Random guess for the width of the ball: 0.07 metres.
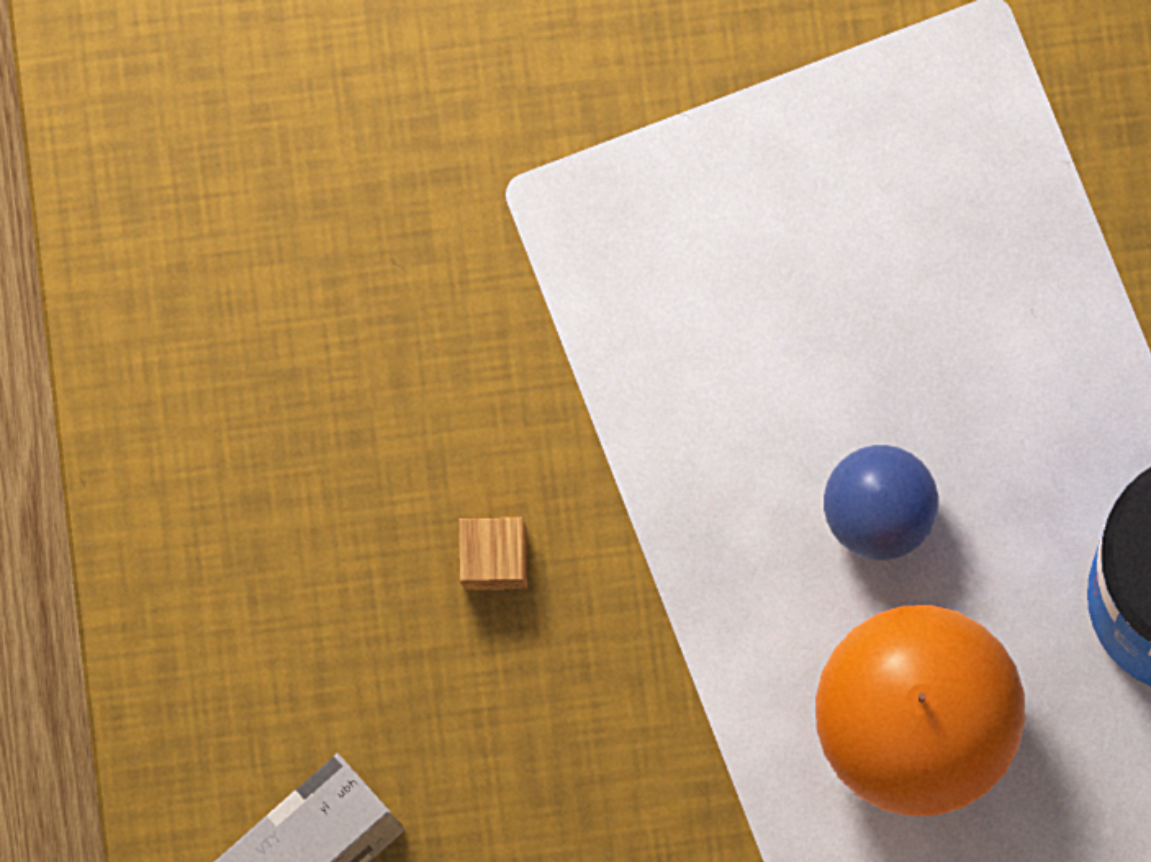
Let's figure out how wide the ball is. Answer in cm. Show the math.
Depth ≈ 187.9 cm
Edge pixels: (824, 502), (937, 502)
Span in pixels = 937 - 824 = 113 px
Focal length ≈ 5120 px
True span = depth × span in pixels / focal length = 187.9 × 113 / 5120 = 4.1 cm
